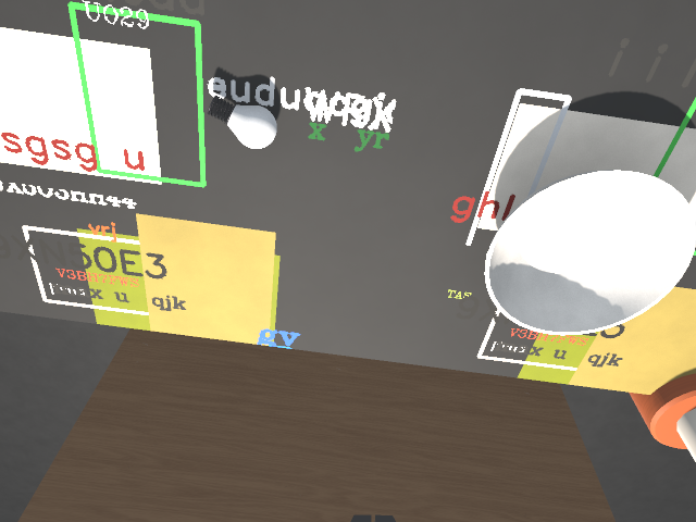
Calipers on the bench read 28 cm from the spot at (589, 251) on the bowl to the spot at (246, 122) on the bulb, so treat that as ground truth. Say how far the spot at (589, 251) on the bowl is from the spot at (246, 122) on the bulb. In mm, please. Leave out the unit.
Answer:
280
